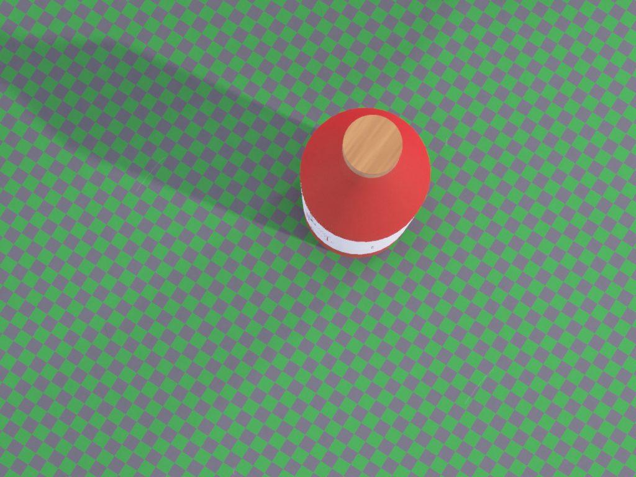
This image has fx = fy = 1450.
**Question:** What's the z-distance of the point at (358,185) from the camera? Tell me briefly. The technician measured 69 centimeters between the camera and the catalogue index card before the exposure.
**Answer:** Roughly 78.1 centimeters.

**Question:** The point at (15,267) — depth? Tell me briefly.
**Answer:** Depth: 102.5 centimeters.

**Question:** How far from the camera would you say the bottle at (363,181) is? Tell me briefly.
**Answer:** The bottle at (363,181) sits about 76.3 centimeters away.

